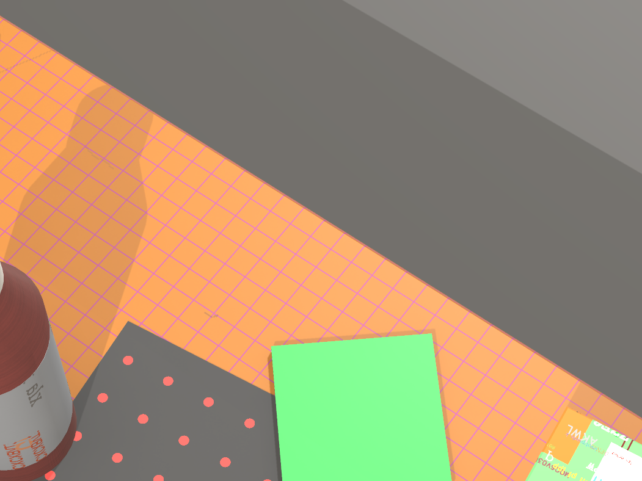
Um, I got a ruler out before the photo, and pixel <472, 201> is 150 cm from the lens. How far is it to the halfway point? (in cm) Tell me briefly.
It works out to 75 cm.

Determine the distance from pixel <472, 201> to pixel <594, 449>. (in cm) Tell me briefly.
The 3D distance between pixel <472, 201> and pixel <594, 449> comes to 74.8 cm.

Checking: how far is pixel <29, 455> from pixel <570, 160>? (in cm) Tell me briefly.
A string stretched from pixel <29, 455> to pixel <570, 160> would measure 64.9 cm.

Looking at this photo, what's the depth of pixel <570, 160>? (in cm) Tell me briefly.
Measured from the camera, pixel <570, 160> is 135.6 cm away.

